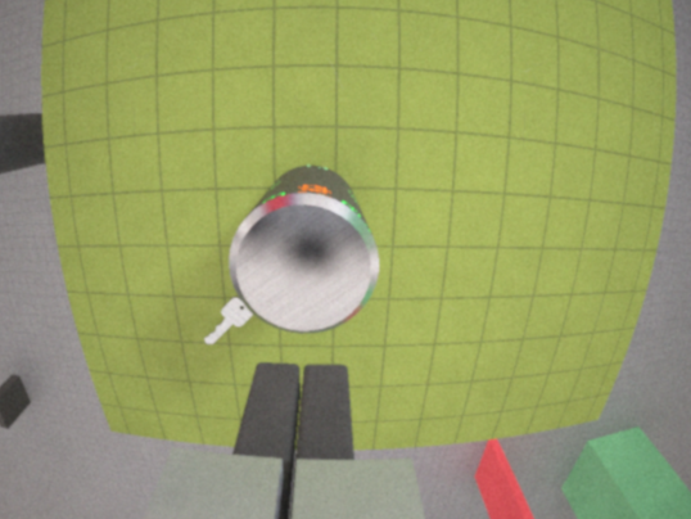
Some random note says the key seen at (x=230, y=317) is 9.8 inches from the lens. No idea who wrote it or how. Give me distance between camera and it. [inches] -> 11.9 inches
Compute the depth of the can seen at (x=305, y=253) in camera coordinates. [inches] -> 6.4 inches
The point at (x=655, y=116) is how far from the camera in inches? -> 10.4 inches
